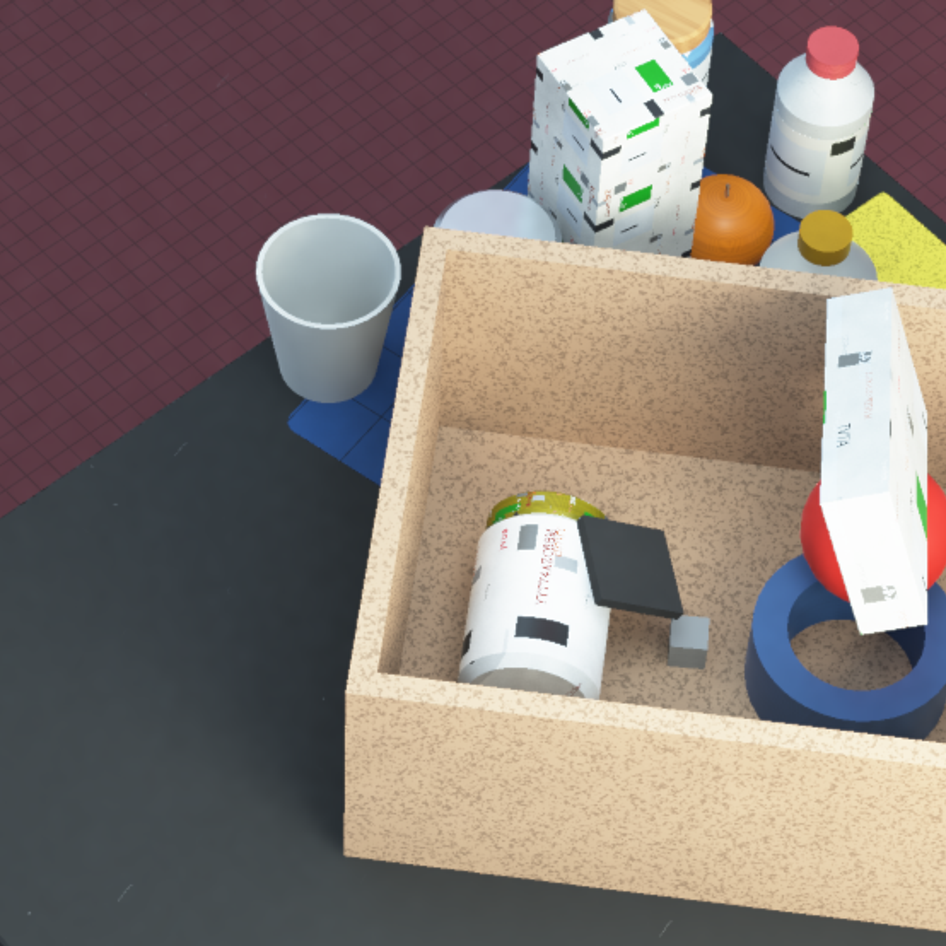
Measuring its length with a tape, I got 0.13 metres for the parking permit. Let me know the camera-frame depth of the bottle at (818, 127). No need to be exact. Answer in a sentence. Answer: The depth is 2.2 metres.
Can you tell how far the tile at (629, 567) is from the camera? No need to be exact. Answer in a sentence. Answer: That's 2.1 metres.
